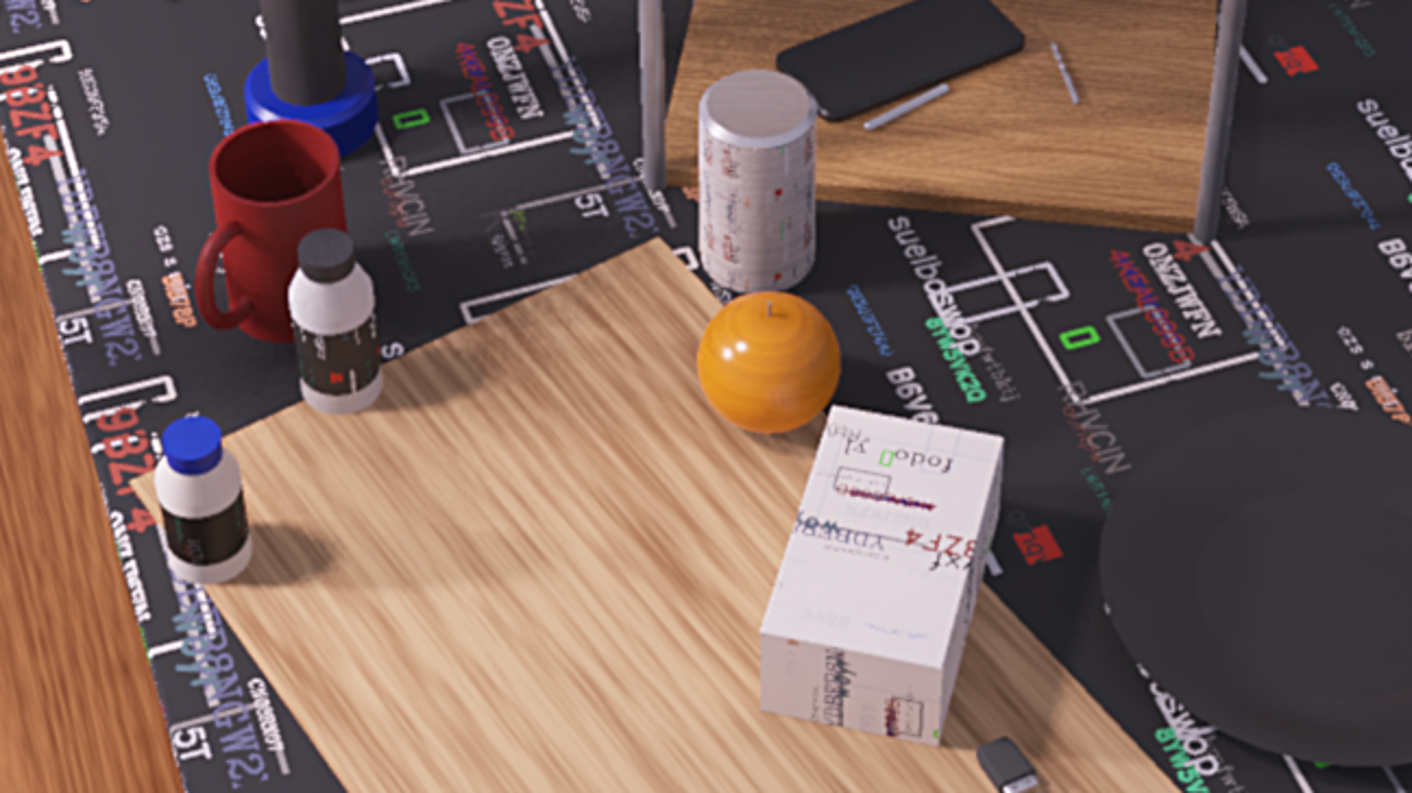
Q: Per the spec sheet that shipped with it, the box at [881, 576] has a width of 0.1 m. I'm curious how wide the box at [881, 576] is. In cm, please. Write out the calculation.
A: Real size = 10.0 cm (your figure)
Answer: 10.0 cm
